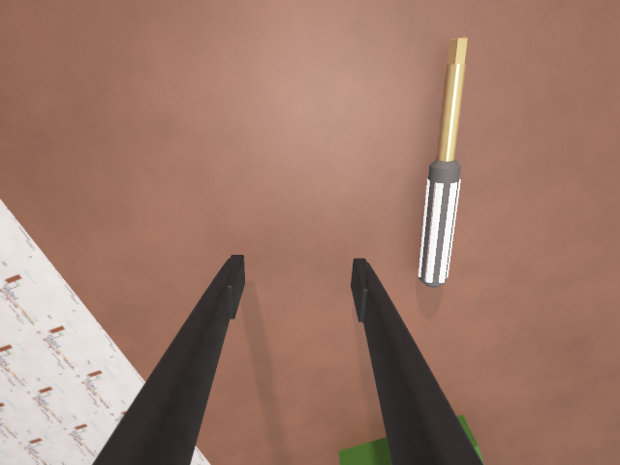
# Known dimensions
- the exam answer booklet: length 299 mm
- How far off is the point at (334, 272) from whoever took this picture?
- 198 mm.
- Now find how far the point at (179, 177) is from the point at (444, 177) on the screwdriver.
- 131 mm.
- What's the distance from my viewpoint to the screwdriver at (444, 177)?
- 162 mm.
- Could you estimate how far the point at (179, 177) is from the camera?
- 173 mm.
